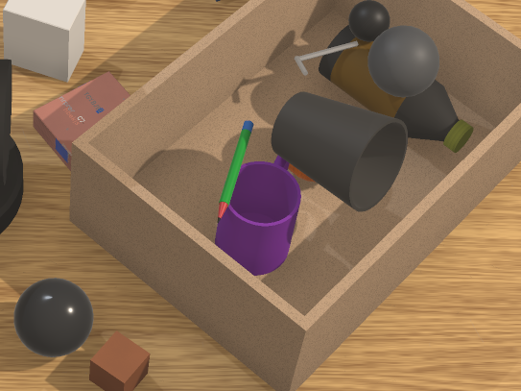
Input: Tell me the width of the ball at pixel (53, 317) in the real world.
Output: 0.07 meters
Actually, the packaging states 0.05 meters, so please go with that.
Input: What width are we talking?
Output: 0.05 meters
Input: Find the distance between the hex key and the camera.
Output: 1.15 meters
